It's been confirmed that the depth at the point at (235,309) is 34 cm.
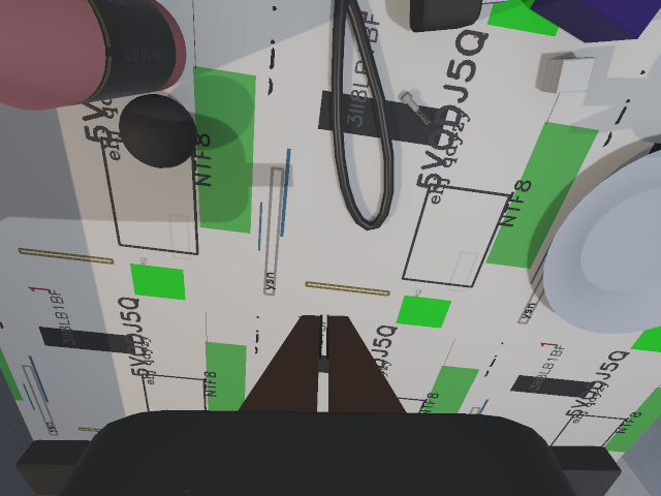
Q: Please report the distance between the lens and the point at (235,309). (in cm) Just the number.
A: 34
